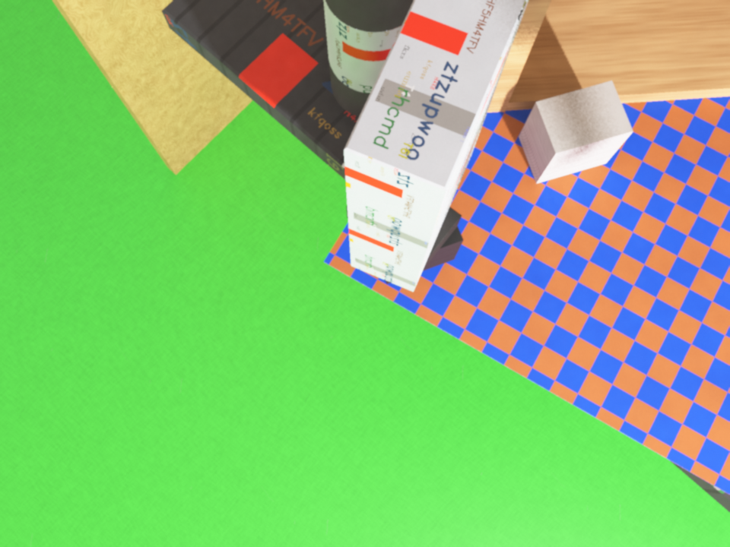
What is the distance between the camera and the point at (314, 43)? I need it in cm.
55
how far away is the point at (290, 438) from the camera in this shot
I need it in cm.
119.5
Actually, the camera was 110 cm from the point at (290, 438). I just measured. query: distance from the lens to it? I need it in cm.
110
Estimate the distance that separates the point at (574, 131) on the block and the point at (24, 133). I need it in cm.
103.7
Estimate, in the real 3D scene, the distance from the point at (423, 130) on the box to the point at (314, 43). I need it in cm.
28.8
